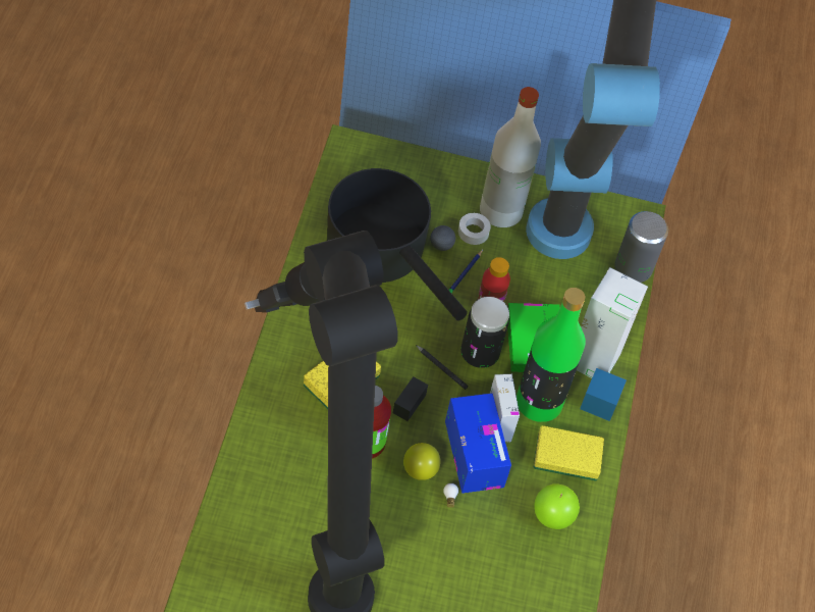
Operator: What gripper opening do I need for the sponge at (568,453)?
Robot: Roughly 7 cm.
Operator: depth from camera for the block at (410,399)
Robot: It's 236 cm away.
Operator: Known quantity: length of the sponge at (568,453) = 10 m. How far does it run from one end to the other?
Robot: Roughly 10 cm. The 10 m figure must have the wrong number or unit.
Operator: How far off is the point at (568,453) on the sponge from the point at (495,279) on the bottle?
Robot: Straight line: 30 cm.
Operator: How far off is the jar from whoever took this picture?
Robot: Its depth is about 236 cm.
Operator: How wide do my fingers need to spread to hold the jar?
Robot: Just about 6 cm.
